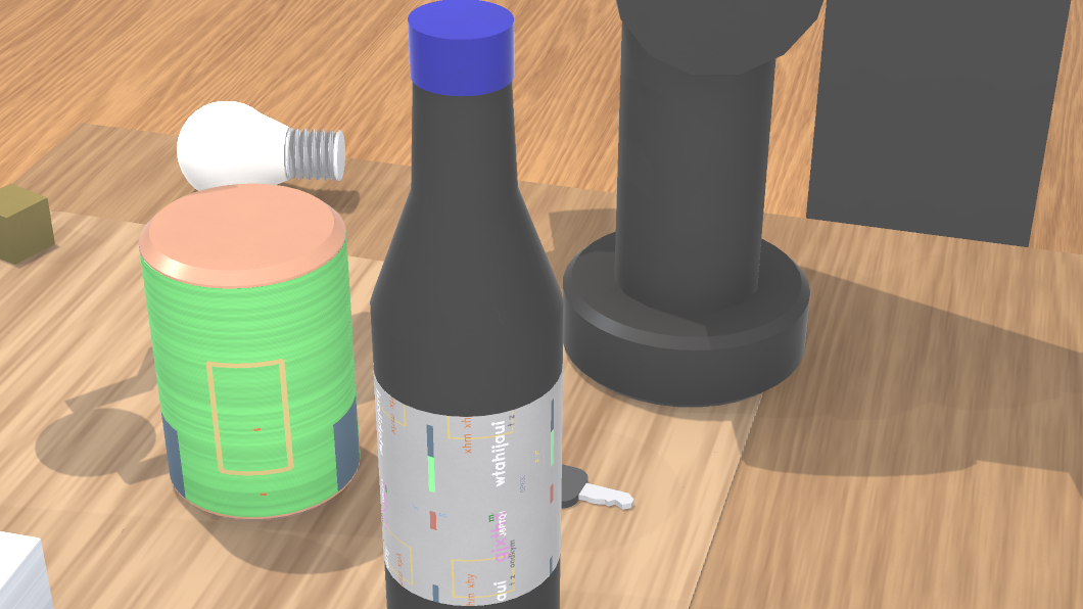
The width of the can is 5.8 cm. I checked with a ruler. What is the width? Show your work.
Real span = 5.8 cm, as given
So the width is 5.8 cm.
